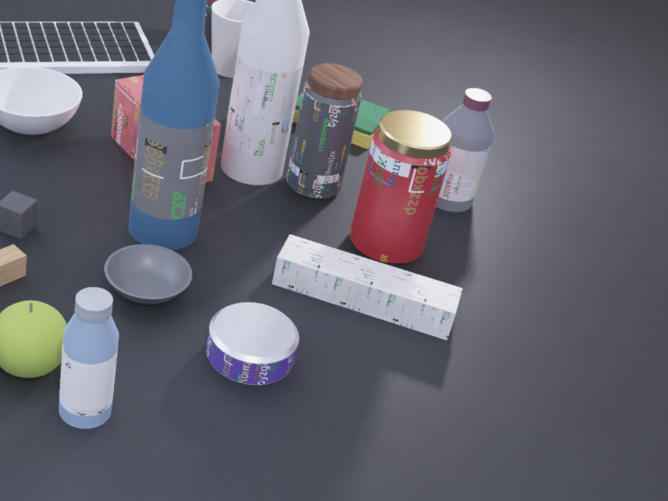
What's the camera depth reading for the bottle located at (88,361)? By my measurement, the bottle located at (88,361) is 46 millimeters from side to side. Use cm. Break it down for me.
Actual size: about 4.6 cm (from the question)
Edges: (62, 355), (116, 360)
Apparent size = sqrt((116 - 62)^2 + (360 - 355)^2) = 54 px
Focal length: about 1090 px
Depth = focal length * actual size / apparent size = 1090 * 4.6 / 54 = 92.9 cm
